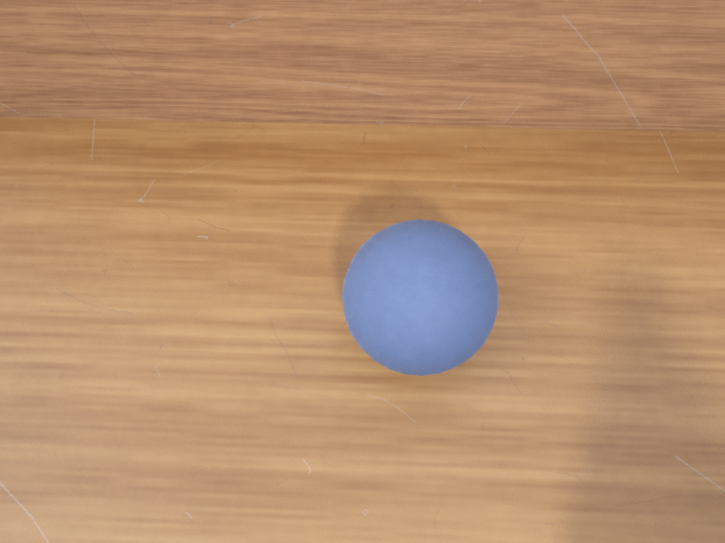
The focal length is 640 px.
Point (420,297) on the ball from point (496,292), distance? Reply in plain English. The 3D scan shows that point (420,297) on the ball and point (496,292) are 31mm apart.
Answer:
Straight line: 31mm.
